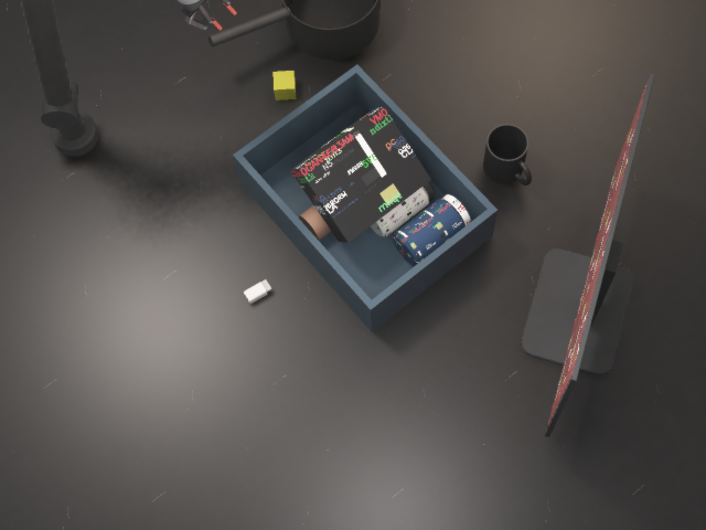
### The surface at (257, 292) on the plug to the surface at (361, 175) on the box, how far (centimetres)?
around 30 cm

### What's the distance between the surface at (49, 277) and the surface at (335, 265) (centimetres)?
around 56 cm

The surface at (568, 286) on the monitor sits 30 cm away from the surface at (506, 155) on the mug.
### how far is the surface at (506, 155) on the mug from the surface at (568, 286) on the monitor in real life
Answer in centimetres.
30 cm

